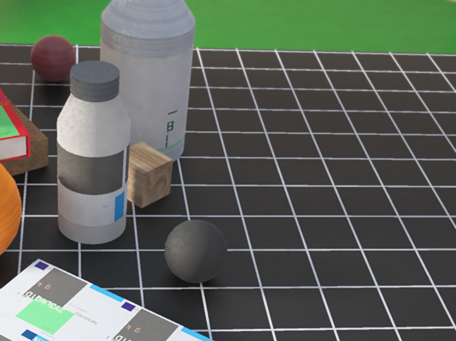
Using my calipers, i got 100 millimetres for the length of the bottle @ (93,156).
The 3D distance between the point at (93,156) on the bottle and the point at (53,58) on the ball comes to 183 millimetres.
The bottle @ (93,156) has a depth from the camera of 437 millimetres.
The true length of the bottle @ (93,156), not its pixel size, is 100 millimetres.
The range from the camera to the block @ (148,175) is 491 millimetres.
